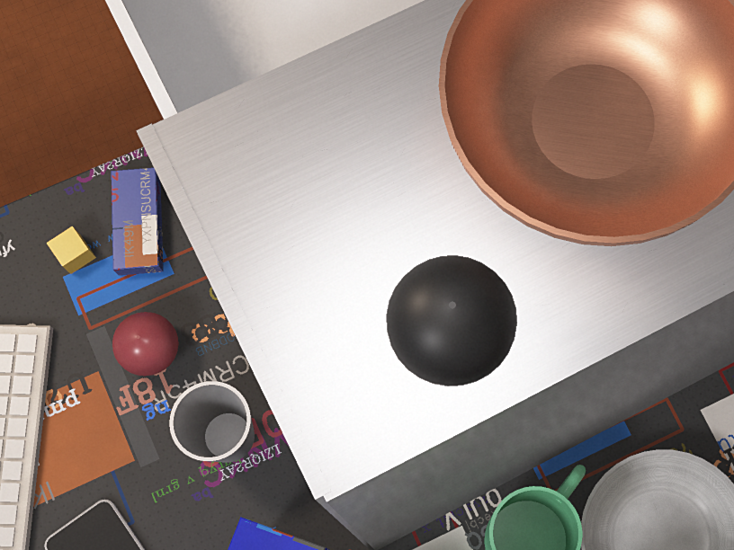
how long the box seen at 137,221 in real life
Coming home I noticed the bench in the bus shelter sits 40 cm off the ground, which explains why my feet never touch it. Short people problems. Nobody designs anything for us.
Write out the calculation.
Depth: about 115.0 cm
Endpoints: (135, 169), (138, 273)
Span in pixels = sqrt((138 - 135)^2 + (273 - 169)^2) = 104 px
Focal length: about 1250 px
True span = depth * span in pixels / focal length = 115.0 * 104 / 1250 = 9.6 cm
